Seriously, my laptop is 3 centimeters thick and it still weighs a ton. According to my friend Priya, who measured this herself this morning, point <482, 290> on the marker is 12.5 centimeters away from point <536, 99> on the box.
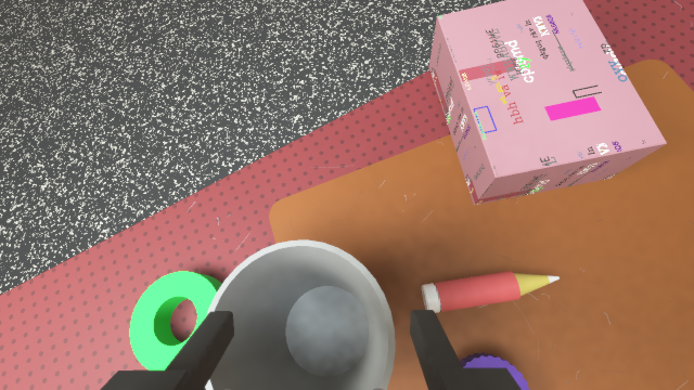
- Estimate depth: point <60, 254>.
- Depth: 116.7 centimeters.
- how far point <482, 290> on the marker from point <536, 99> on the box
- 12.5 centimeters
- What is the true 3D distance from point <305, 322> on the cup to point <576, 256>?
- 19 centimeters
